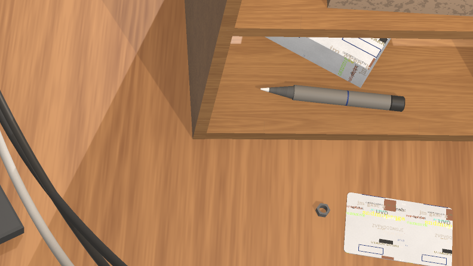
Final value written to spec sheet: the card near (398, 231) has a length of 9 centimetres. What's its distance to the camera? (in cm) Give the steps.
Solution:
True span = 9.0 cm, as given
Endpoints: (345, 222), (451, 238)
Apparent span = sqrt((451 - 345)^2 + (238 - 222)^2) = 107 px
Focal length ≈ 1220 px
Distance from the camera = focal length * true span / apparent span = 1220 * 9.0 / 107 = 102.6 cm
